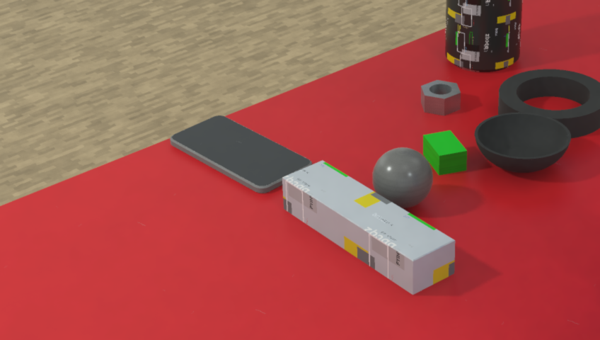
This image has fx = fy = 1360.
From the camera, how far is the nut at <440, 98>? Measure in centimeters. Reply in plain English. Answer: Seen from the camera, the nut at <440, 98> lies at a depth of 142.3 cm.
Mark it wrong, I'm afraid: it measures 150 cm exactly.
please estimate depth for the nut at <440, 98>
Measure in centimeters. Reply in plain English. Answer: The camera is separated from the nut at <440, 98> by 150 cm.
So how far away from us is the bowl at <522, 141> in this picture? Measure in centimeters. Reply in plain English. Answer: The depth of the bowl at <522, 141> is 143.9 cm.
